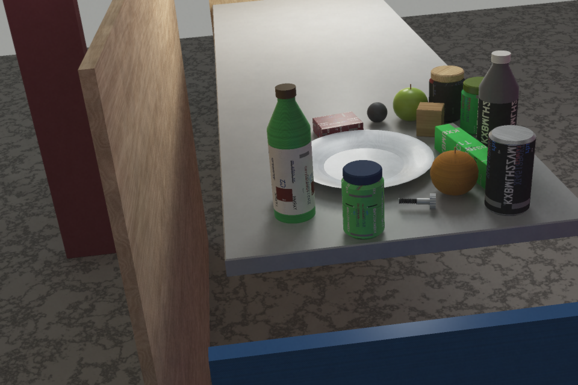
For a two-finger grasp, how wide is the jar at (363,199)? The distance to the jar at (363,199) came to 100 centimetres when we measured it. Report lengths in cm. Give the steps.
Distance = 100.0 cm (your figure)
Edges: (342, 200), (383, 199)
Span in pixels = sqrt((383 - 342)^2 + (200 - 199)^2) = 41 px
Focal length: about 730 px
Real span = distance * span in pixels / focal length = 100.0 * 41 / 730 = 5.6 cm
